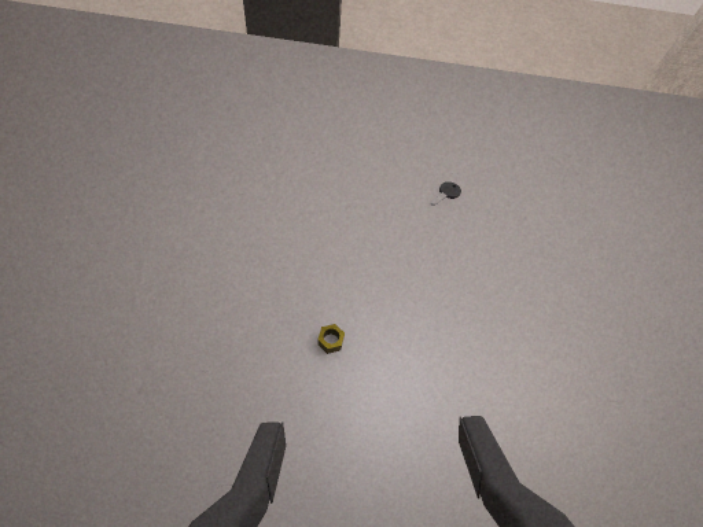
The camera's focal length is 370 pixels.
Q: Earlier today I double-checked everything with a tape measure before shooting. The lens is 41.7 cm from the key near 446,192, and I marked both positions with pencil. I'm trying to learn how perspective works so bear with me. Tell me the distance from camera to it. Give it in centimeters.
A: That's 41.7 cm.
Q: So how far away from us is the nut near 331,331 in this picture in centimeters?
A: 30.1 cm from the camera.
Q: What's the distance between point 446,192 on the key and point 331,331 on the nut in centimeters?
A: I get 21.6 cm.
